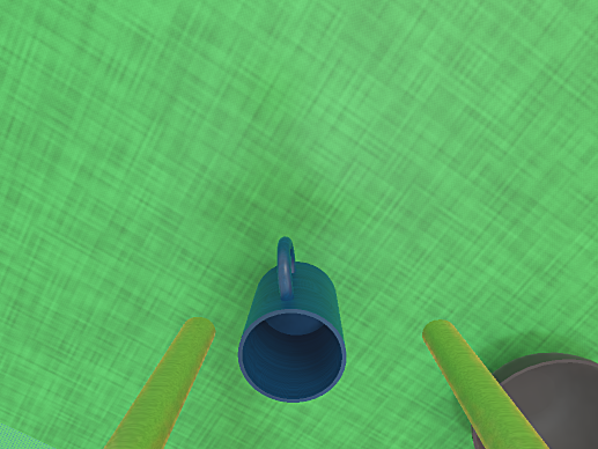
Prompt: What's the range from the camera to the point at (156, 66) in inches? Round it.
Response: Estimated at 11 inches.

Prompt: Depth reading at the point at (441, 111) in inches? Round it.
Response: It's 12 inches away.

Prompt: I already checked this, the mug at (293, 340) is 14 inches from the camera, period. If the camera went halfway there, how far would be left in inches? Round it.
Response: It works out to 7 inches.

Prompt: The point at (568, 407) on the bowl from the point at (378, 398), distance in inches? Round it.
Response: I get 8 inches.

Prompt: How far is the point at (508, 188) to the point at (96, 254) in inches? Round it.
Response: 15 inches

